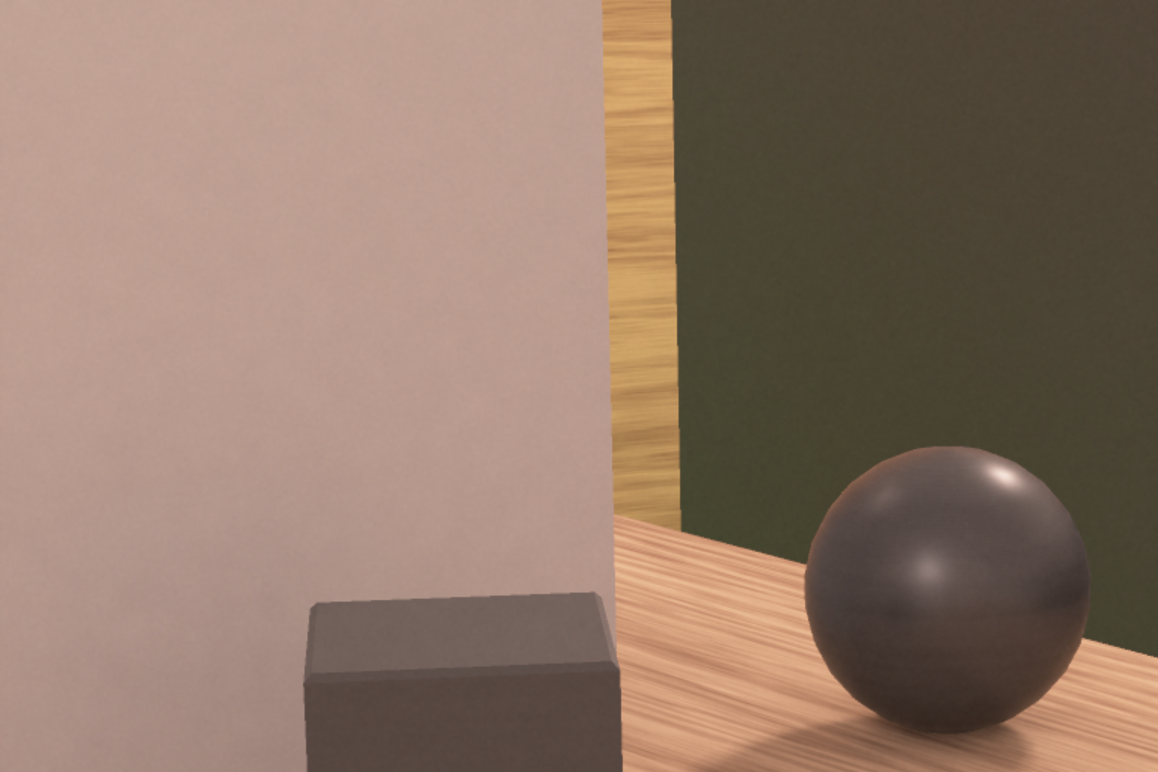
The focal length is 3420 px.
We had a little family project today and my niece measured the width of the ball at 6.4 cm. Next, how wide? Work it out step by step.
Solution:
True size = 6.4 cm (as stated)
So the width is 6.4 cm.
